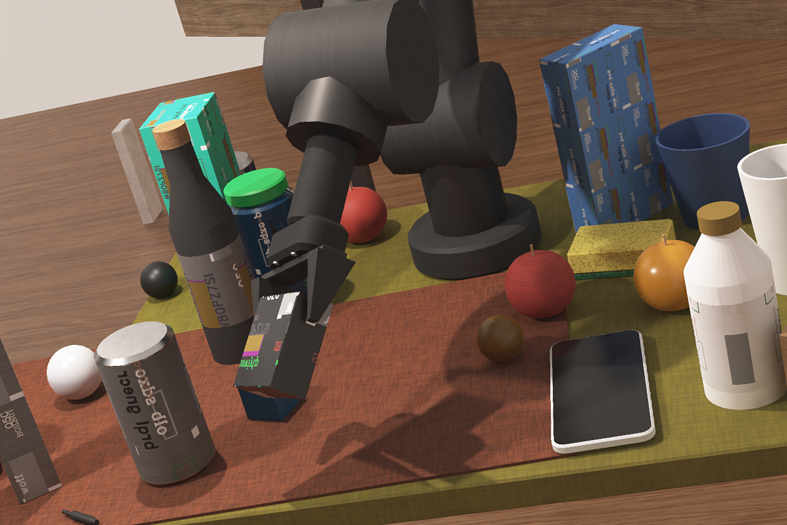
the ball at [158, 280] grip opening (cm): 3.9
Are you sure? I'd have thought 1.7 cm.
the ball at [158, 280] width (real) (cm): 3.9
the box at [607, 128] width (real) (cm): 10.5
